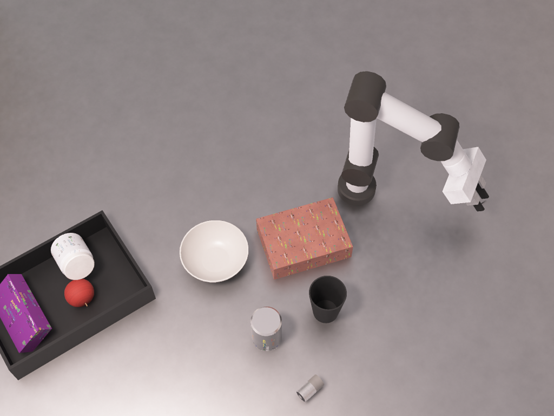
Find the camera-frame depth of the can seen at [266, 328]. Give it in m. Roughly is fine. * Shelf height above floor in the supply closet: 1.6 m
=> That's 1.9 m.
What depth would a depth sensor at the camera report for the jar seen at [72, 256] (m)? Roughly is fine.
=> I'd say 1.9 m.
